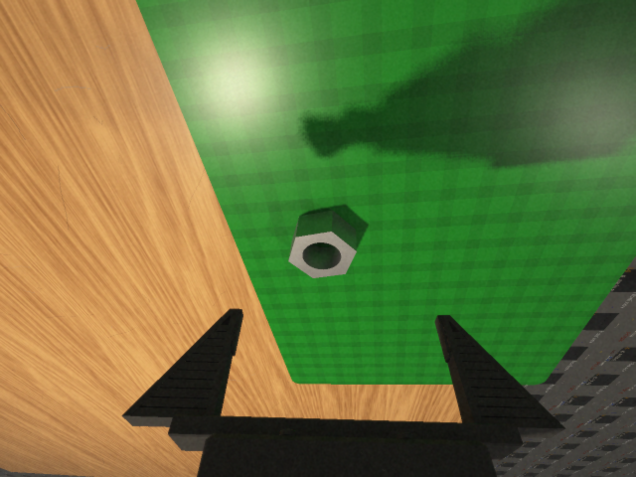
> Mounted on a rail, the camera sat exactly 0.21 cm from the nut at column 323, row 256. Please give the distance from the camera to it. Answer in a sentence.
I think there's been a mix-up: it looks like 22.8 cm, not 0.21 cm.
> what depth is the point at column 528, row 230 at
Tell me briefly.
Looks like 21.3 cm.
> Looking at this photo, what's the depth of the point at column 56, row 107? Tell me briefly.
Depth: 18 cm.
